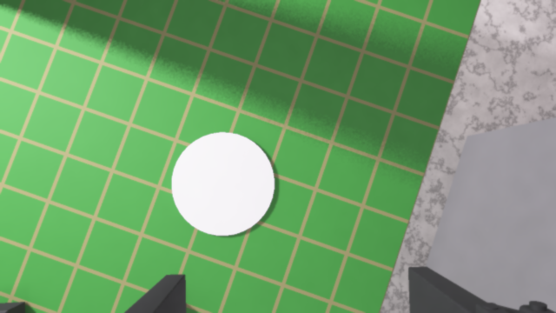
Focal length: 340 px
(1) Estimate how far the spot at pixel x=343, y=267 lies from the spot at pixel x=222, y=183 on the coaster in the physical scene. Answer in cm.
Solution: Estimated: 14.5 cm.
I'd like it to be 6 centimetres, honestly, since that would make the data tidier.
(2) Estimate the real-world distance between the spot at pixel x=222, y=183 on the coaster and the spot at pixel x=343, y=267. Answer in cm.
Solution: Approximately 14.5 cm.
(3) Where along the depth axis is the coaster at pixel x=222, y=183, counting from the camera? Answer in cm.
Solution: It's 33.9 cm away.
